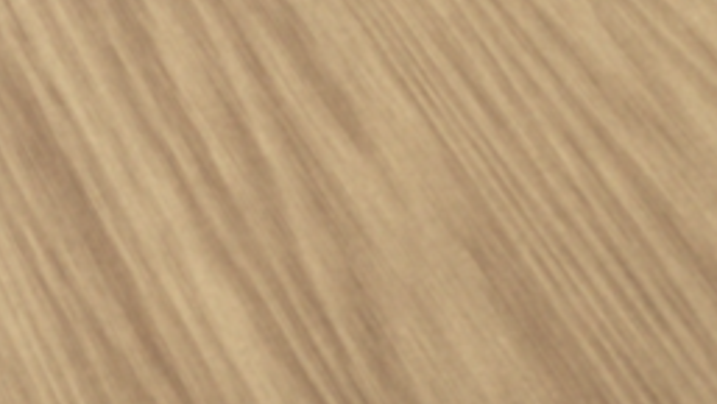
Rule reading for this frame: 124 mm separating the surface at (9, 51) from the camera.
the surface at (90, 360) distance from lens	110 mm
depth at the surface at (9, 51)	124 mm
